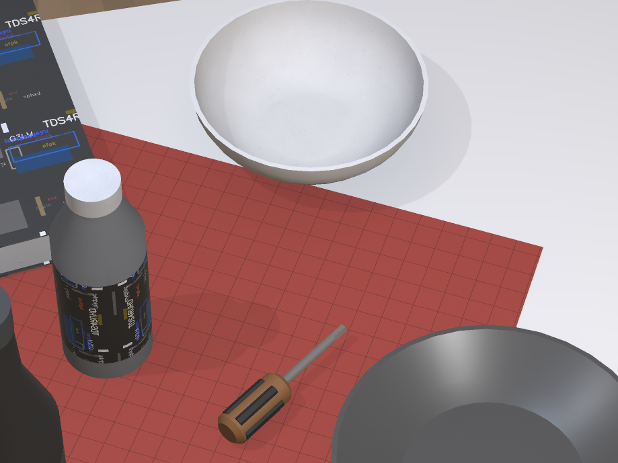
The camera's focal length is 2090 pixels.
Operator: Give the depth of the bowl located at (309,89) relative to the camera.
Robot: About 133cm.
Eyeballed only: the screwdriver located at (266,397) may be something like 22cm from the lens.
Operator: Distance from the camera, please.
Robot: About 116cm.
